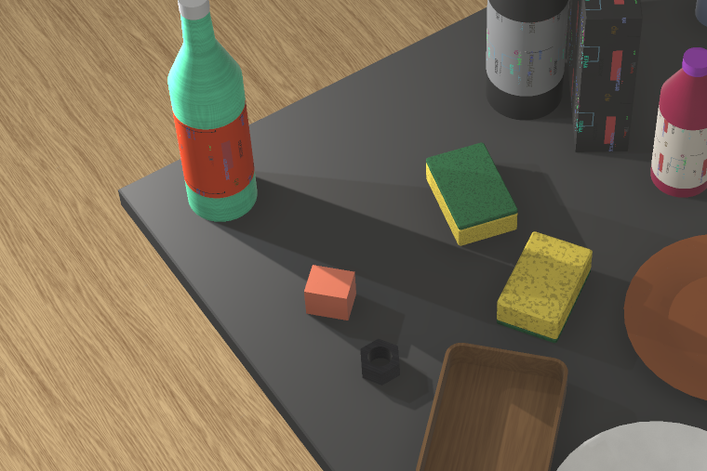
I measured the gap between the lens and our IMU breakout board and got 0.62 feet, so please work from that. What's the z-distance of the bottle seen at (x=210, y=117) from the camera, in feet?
6.4 feet
